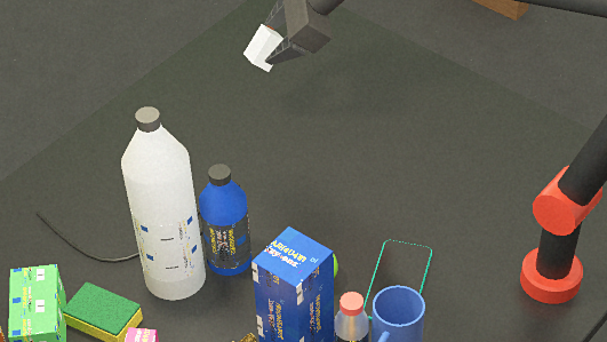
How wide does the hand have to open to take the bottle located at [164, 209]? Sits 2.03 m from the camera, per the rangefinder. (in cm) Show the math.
Distance = 203.0 cm (as stated)
Edge pixels: (130, 209), (194, 196)
Apparent size = √((194 − 130)² + (209 − 196)²) = 65 px
Focal length ≈ 1170 px
True size = distance × apparent size ÷ focal length = 203.0 × 65 ÷ 1170 = 11.3 cm
